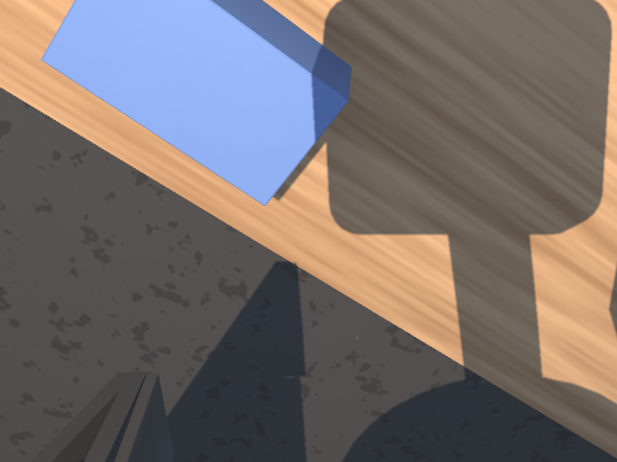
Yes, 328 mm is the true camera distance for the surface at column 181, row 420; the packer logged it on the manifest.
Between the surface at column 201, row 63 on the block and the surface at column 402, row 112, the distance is 69 mm.
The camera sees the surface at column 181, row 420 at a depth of 328 mm.
